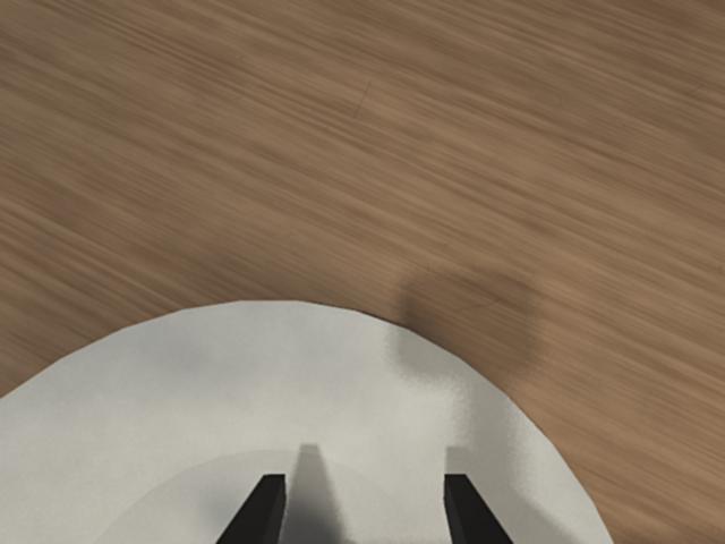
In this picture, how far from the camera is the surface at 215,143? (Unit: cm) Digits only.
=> 21.6
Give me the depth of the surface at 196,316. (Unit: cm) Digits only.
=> 15.9
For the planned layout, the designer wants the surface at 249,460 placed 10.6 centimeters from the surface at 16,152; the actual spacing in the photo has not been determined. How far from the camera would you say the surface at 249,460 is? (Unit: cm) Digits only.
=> 15.9
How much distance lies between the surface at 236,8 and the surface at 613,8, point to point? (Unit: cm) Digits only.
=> 23.7
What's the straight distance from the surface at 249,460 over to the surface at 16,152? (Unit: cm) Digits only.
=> 18
